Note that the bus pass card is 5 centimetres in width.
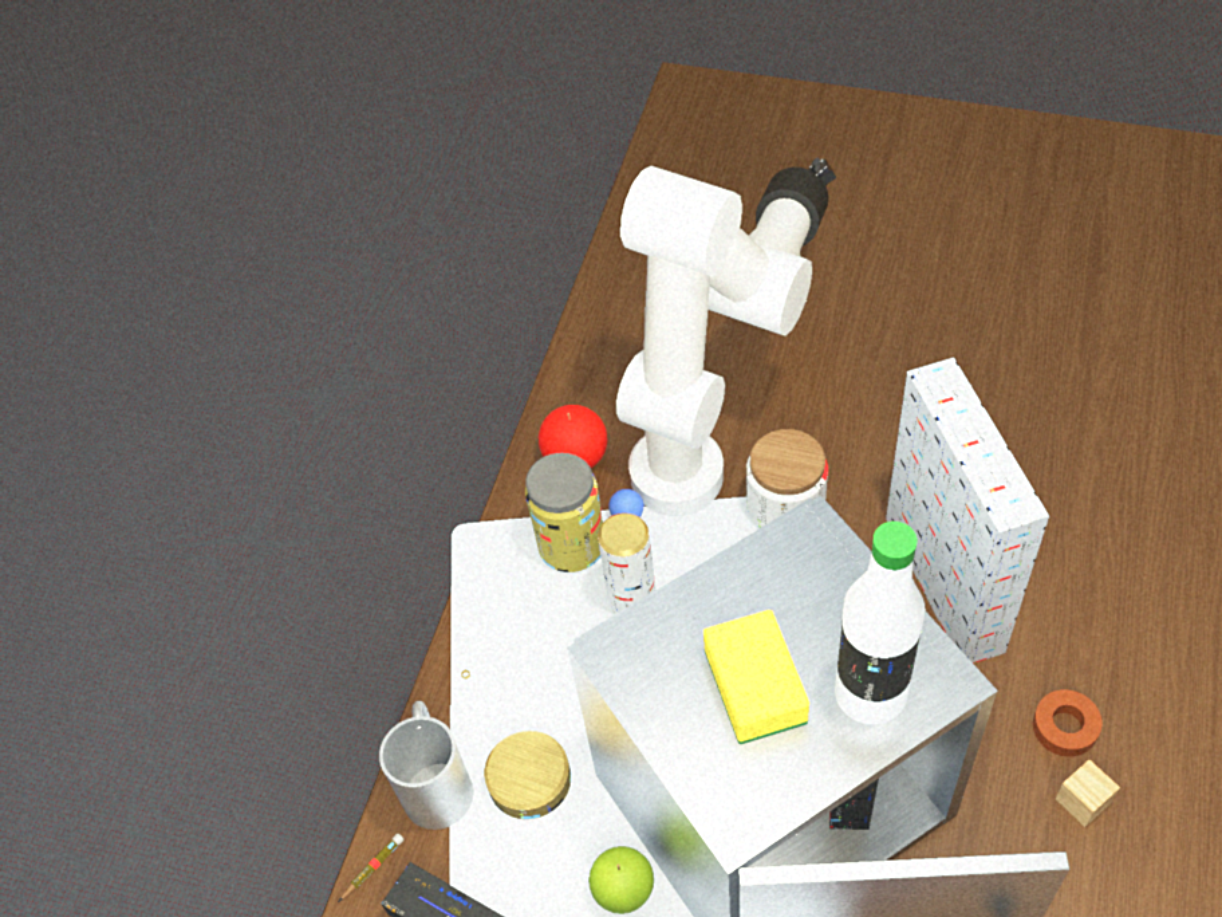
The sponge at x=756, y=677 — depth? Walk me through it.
Real size ≈ 6.5 cm
Endpoints: (718, 690), (792, 662)
Size in the image = √((792 − 718)² + (690 − 662)²) = 79 px
Focal length ≈ 1390 px
Depth = focal length × real size / size in the image = 1390 × 6.5 / 79 = 114.4 cm
